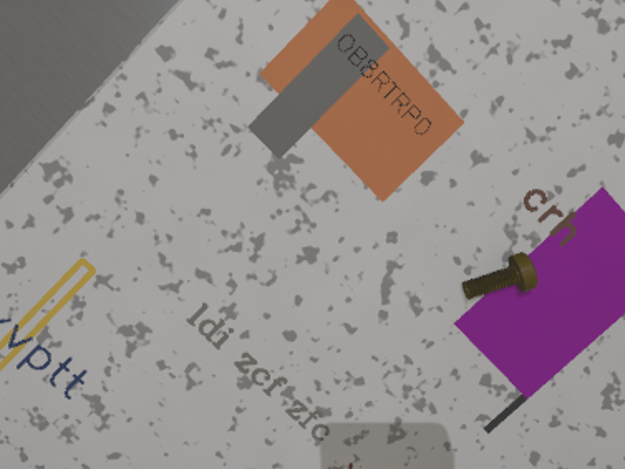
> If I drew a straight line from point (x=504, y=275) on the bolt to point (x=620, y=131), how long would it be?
around 7.3 centimetres
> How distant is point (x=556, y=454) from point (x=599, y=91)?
around 15.3 centimetres
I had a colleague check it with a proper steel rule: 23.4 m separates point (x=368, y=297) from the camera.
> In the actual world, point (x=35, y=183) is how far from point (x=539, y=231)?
around 20 centimetres
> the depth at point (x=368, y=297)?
23.4 m can't be right. It looks like about 23.4 centimetres.
